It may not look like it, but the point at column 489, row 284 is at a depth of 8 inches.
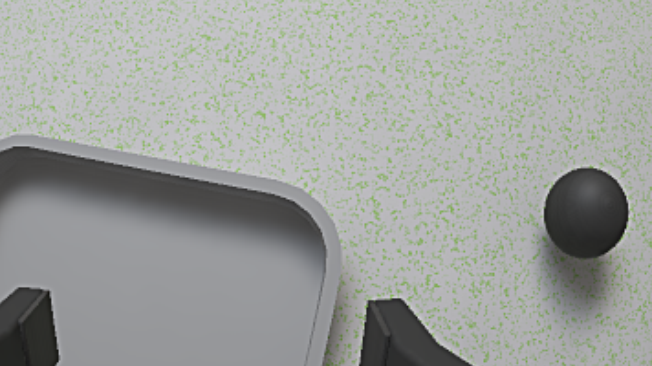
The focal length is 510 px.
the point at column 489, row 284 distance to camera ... 8 inches
